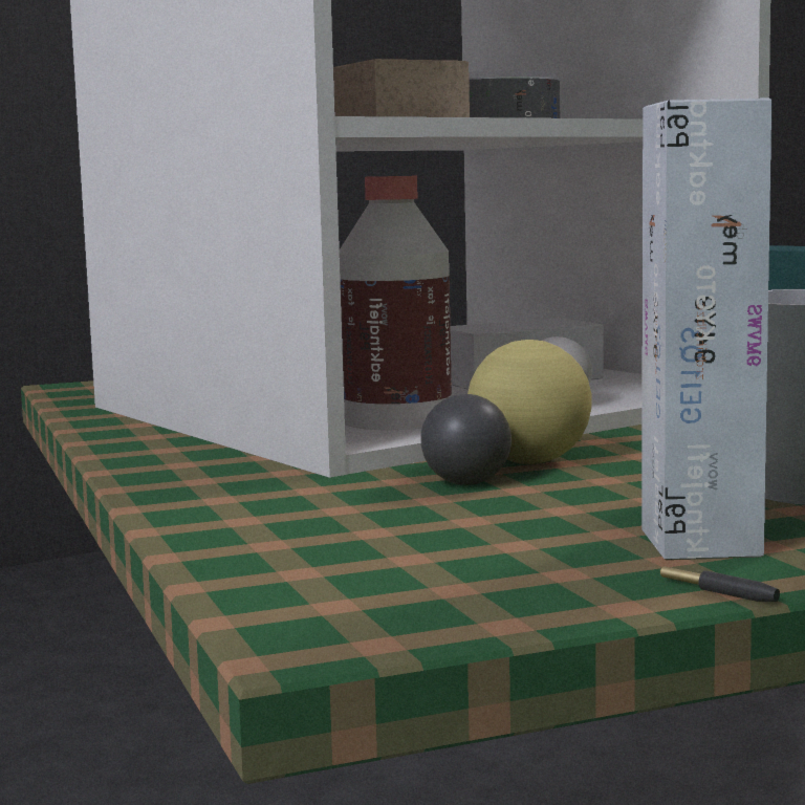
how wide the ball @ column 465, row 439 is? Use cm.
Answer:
4.4
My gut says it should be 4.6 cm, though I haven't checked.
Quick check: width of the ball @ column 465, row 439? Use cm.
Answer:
4.4
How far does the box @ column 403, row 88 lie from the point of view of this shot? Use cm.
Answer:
75.9
